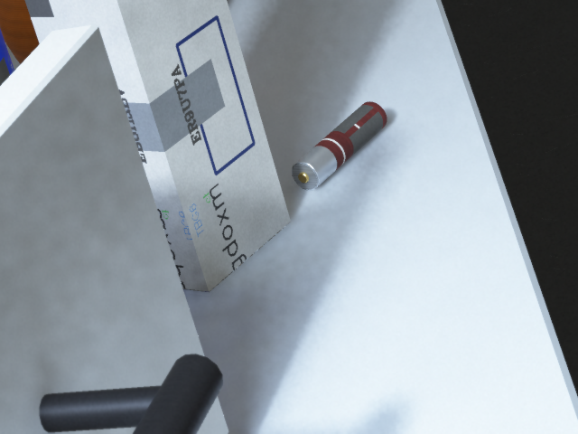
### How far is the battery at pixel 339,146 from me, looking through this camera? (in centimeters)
63.1cm

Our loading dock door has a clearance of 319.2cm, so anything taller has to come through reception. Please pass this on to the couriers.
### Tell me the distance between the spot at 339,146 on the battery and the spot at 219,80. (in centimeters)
6.9cm

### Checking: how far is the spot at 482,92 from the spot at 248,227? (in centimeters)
221.2cm

